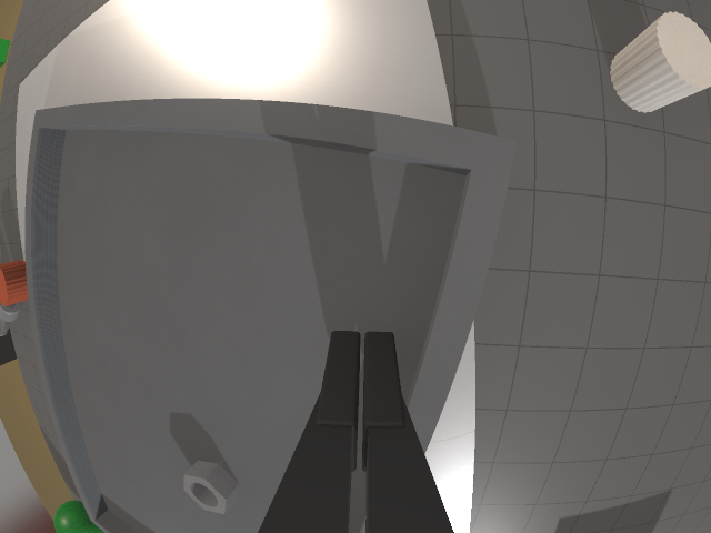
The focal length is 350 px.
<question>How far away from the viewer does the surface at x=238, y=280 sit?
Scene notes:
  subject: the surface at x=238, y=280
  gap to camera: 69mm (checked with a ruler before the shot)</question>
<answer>69mm</answer>
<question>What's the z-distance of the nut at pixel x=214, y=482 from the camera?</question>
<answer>about 76mm</answer>
